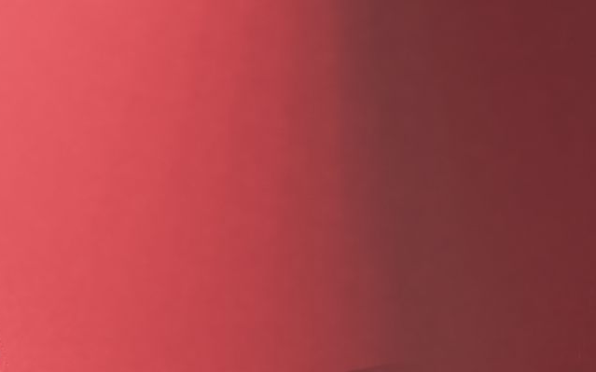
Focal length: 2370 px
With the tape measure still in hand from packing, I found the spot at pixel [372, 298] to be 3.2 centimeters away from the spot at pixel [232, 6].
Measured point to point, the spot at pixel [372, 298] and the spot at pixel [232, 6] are 3.2 centimeters apart.
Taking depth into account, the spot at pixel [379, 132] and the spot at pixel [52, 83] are 2.9 centimeters apart.
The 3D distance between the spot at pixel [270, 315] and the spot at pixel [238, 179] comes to 1.4 centimeters.
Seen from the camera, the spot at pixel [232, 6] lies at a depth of 19.4 centimeters.
